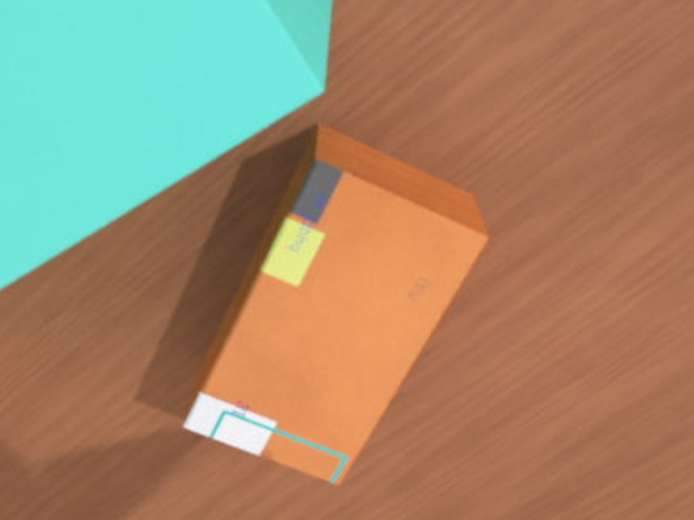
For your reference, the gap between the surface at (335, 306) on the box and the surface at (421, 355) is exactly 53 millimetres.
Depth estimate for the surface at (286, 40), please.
about 122 millimetres
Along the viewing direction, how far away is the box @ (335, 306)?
about 214 millimetres
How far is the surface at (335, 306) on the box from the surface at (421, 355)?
53 millimetres
